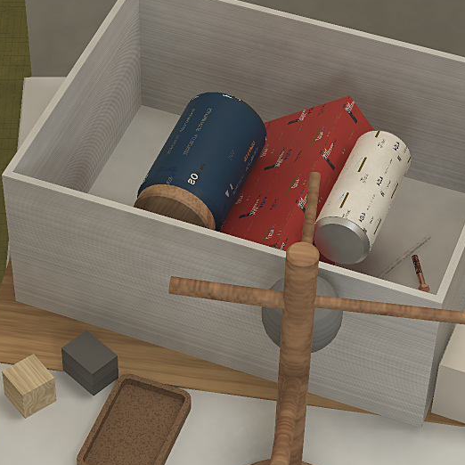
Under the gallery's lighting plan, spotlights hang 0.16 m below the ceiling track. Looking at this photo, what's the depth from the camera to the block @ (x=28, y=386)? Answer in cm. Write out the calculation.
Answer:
Physical size ≈ 4.6 cm
Opposite edges: (8, 398), (50, 373)
Size in pixels = √((50 − 8)² + (398 − 373)²) = 49 px
Focal length ≈ 1730 px
Depth = focal length × physical size / size in pixels = 1730 × 4.6 / 49 = 162.4 cm
